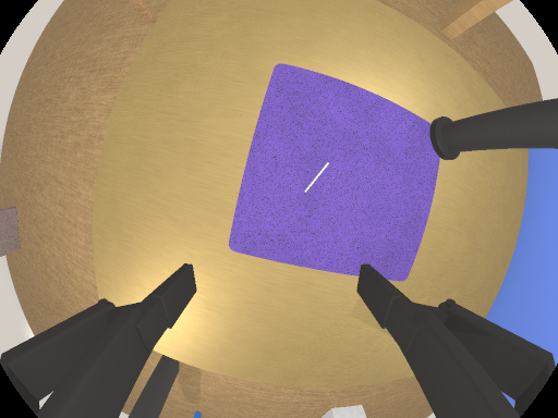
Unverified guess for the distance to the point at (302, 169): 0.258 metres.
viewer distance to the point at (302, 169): 0.295 metres.
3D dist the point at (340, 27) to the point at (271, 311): 0.56 metres.
